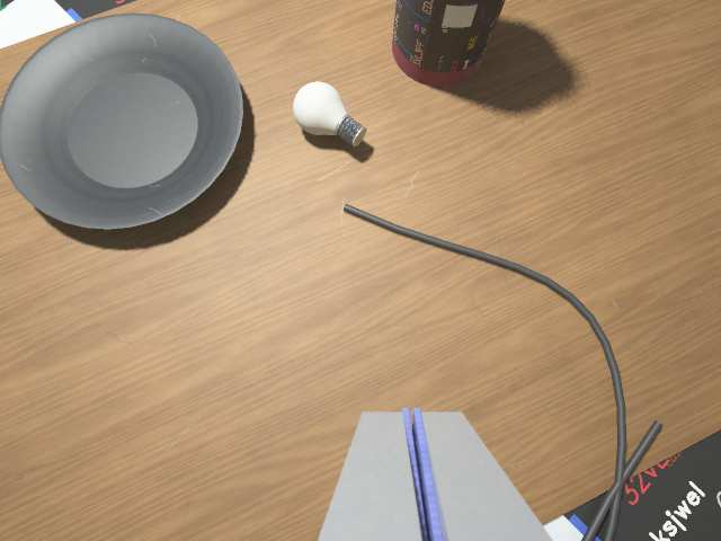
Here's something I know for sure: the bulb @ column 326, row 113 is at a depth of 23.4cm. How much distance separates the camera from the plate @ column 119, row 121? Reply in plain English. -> The range from the camera to the plate @ column 119, row 121 is 25.2cm.
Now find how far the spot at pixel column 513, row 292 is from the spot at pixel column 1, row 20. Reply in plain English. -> As the crow flies, the spot at pixel column 1, row 20 to the spot at pixel column 513, row 292 is 31.3cm.
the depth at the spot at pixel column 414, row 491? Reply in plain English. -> In camera coordinates, the spot at pixel column 414, row 491 has a depth of 5.9cm.
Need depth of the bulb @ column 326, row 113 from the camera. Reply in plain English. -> Along the camera's viewing axis, the bulb @ column 326, row 113 is 23.4cm out.
